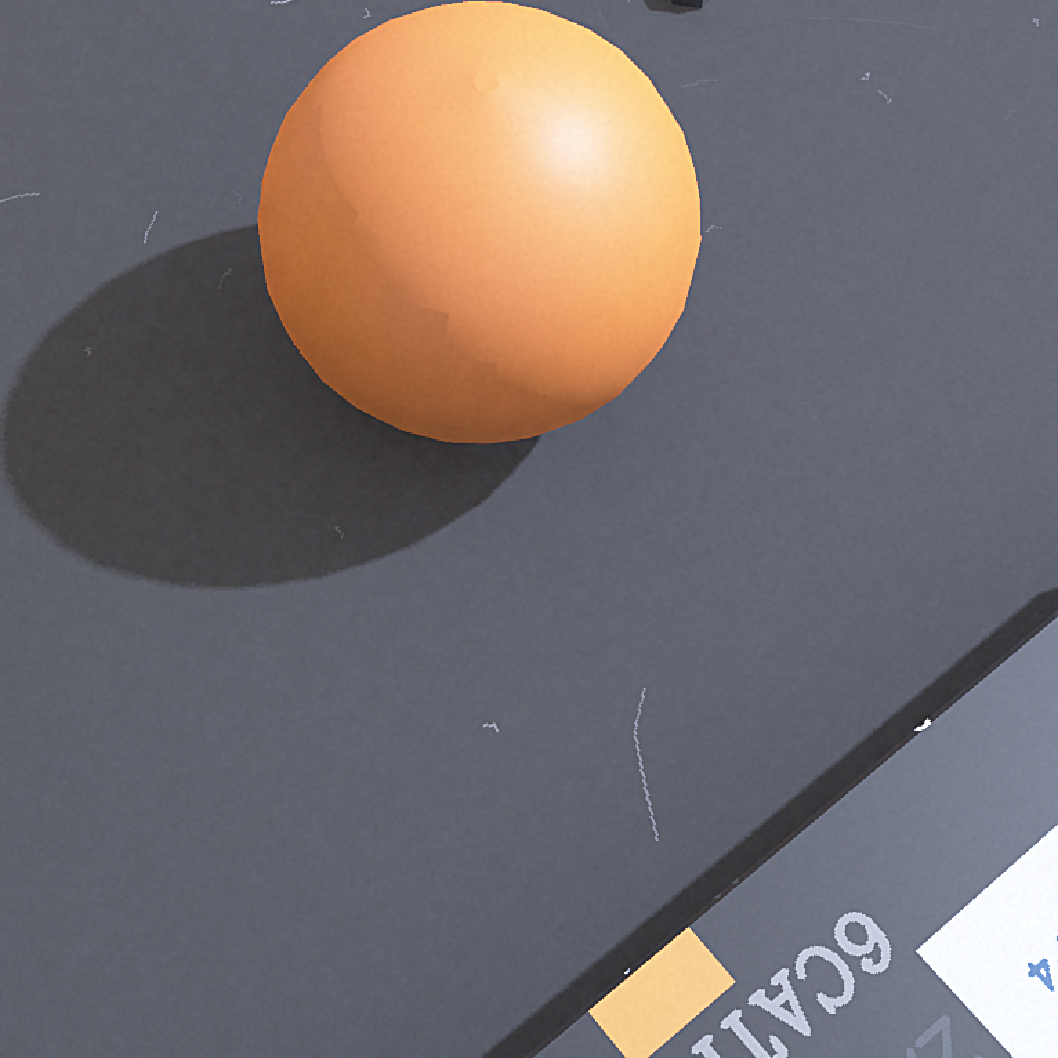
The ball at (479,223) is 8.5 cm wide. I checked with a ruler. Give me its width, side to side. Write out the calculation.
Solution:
Real size = 8.5 cm (from the question)
Answer: 8.5 cm
